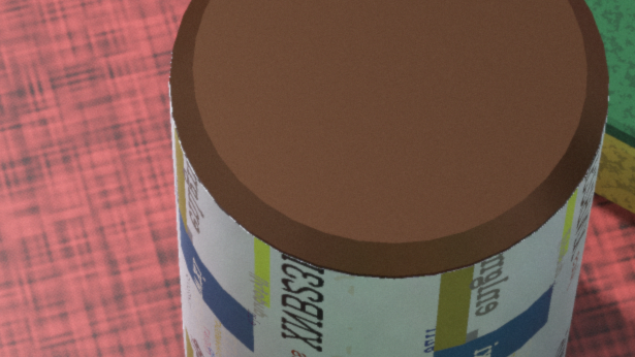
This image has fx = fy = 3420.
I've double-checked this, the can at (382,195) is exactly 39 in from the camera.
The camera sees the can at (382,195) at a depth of 39 in.
